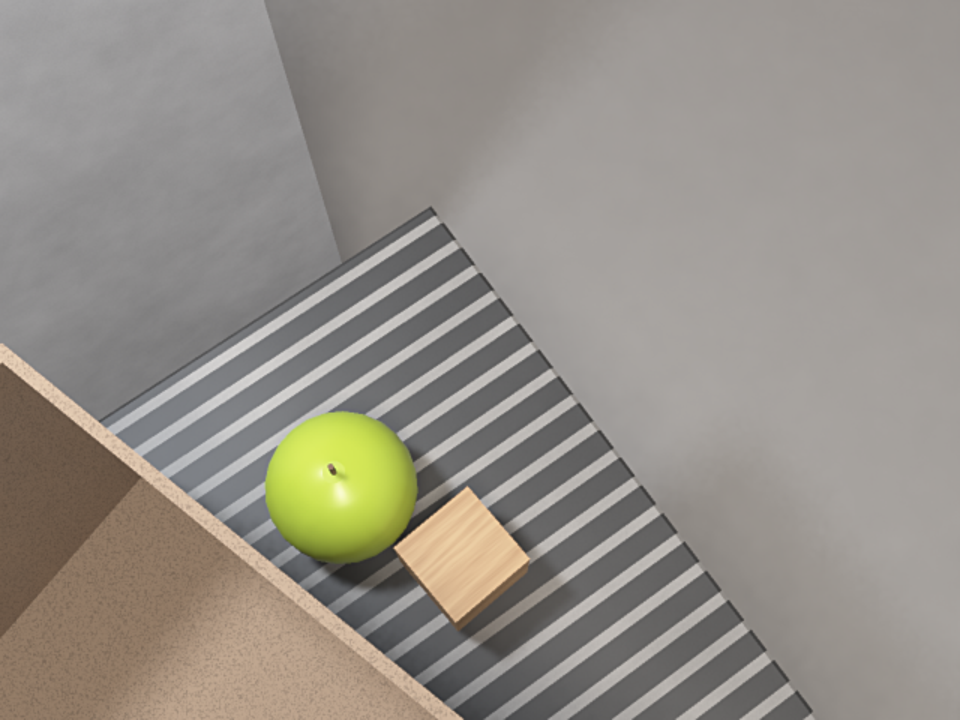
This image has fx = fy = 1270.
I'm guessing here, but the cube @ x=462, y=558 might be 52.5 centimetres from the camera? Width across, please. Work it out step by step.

Distance ≈ 50.4 cm
Endpoints: (425, 590), (501, 526)
Apparent size = √((501 − 425)² + (590 − 526)²) = 99 px
True size = distance × apparent size ÷ focal length = 50.4 × 99 ÷ 1270 = 3.9 cm
